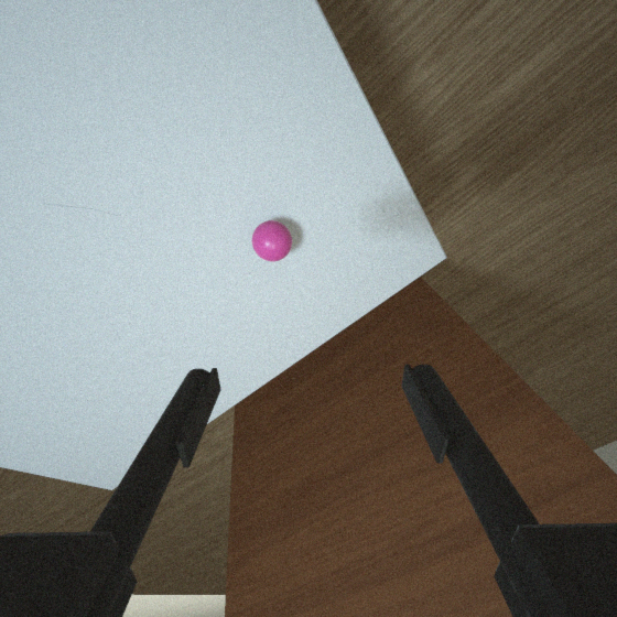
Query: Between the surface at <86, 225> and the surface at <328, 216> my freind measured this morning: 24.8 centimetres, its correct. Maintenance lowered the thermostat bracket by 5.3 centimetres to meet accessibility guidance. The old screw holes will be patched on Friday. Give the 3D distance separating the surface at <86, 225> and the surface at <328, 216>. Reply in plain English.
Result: The direct distance between the surface at <86, 225> and the surface at <328, 216> works out to 24.8 centimetres.
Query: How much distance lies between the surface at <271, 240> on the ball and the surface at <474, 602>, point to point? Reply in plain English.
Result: Measured in 3D, the distance from the surface at <271, 240> on the ball to the surface at <474, 602> is 57.9 centimetres.
